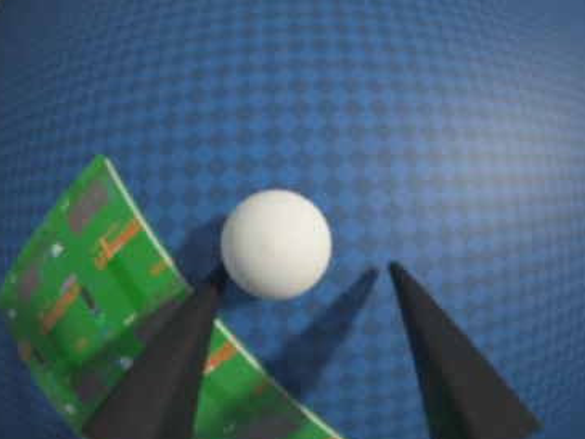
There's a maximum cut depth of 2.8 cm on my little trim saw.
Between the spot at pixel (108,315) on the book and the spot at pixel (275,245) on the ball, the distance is 11.2 cm.
